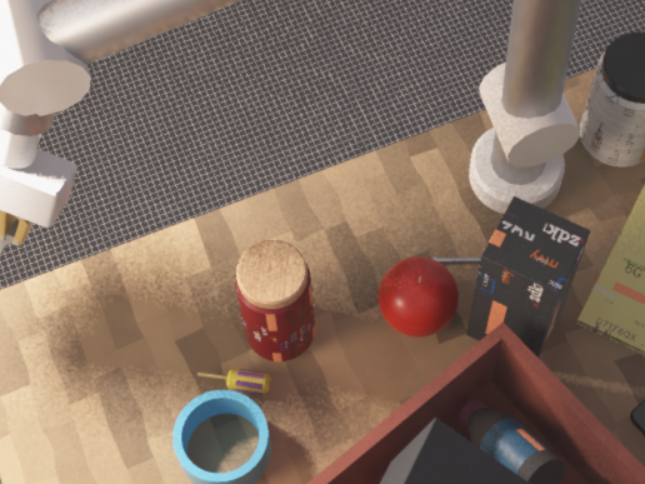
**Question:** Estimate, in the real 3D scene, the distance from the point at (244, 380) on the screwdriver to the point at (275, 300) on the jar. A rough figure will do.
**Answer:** About 6 inches

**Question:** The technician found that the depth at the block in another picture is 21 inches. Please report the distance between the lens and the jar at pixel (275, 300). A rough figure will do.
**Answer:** About 48 inches

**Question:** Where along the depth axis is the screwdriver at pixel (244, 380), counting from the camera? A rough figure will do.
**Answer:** About 52 inches

